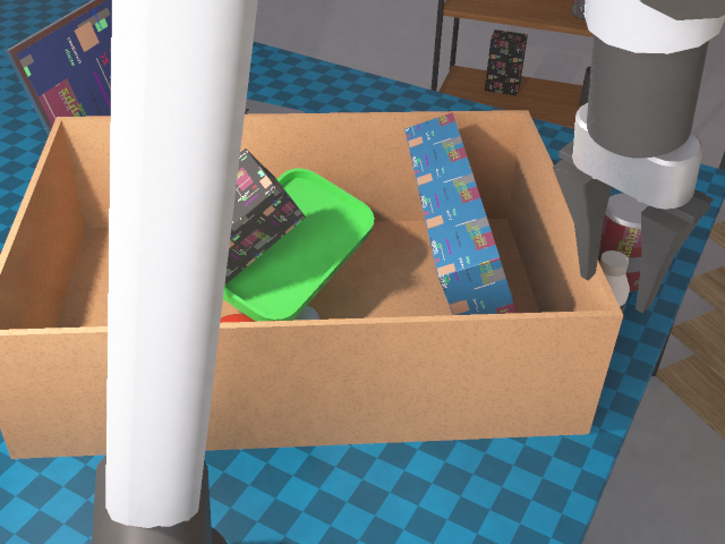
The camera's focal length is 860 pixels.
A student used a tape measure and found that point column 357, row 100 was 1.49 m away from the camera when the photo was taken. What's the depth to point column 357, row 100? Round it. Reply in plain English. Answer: Measured from the camera, point column 357, row 100 is 1.49 m away.
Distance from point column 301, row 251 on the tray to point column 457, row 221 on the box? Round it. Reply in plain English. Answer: The distance from point column 457, row 221 on the box to point column 301, row 251 on the tray is 0.2 m.
